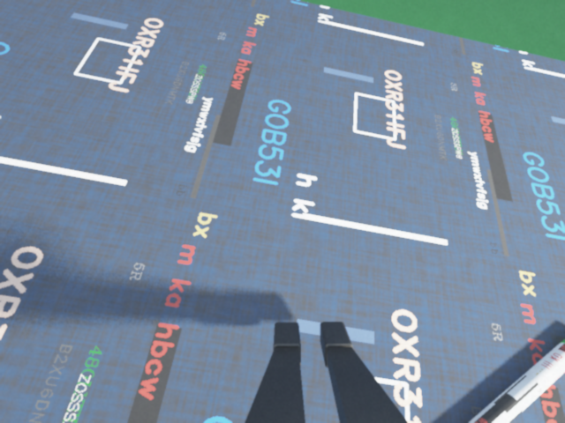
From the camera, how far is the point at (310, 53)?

22.6 centimetres

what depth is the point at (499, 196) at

19.1 centimetres

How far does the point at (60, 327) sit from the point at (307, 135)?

15.3 centimetres

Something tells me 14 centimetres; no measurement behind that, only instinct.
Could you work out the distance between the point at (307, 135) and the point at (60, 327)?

15.3 centimetres

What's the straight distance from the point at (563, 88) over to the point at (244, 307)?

29.6 centimetres

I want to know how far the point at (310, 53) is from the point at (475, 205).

14.9 centimetres

